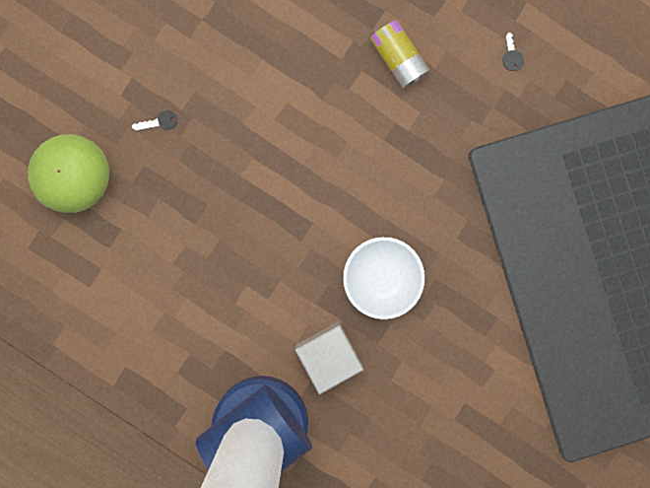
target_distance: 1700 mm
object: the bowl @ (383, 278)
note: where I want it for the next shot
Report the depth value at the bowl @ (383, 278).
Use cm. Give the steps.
Real size ≈ 7.9 cm
Endpoints: (344, 278), (423, 278)
Apparent size = 423 - 344 = 79 px
Focal length ≈ 980 px
Depth = focal length × real size / apparent size = 980 × 7.9 / 79 = 98.0 cm
